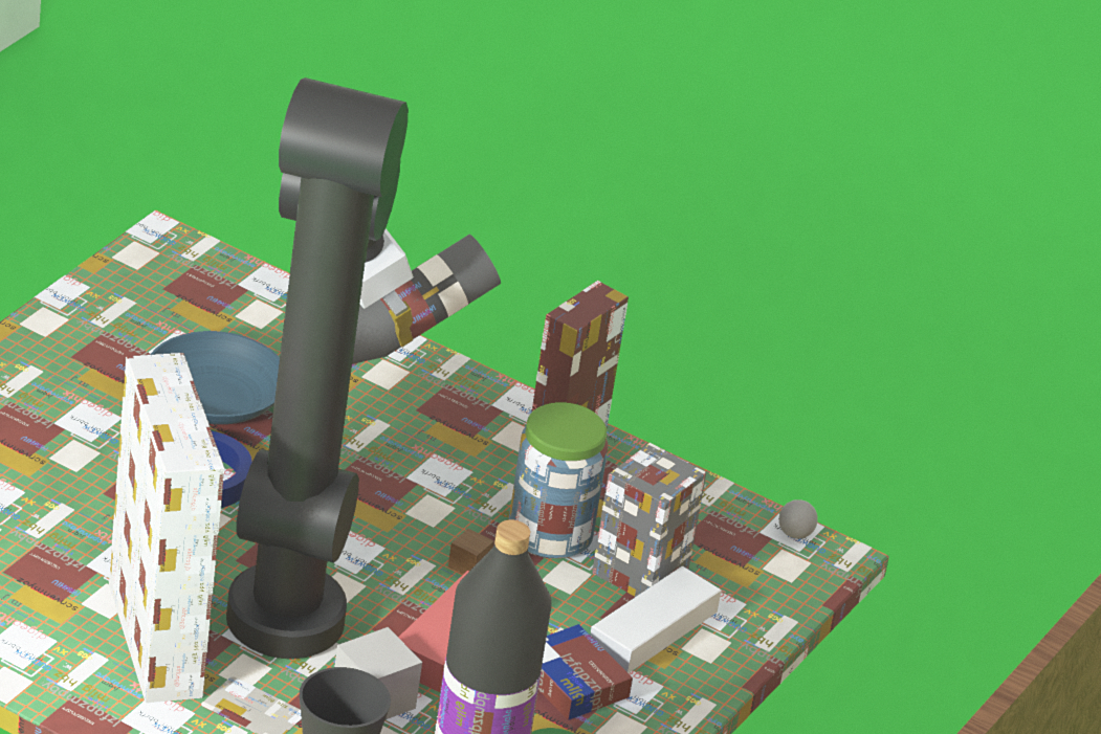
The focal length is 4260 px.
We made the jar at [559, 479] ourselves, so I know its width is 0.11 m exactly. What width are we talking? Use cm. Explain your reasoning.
Physical size = 11.0 cm (your figure)
Answer: 11.0 cm
